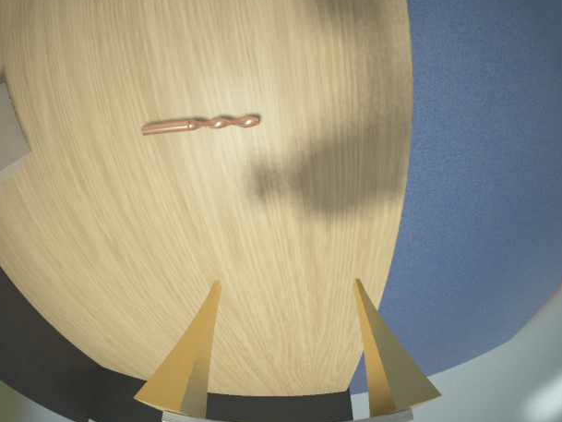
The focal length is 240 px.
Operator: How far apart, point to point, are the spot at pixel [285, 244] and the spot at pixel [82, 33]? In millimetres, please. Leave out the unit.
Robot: 267
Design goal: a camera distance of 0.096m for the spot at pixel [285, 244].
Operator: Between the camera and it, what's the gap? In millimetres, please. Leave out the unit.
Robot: 217
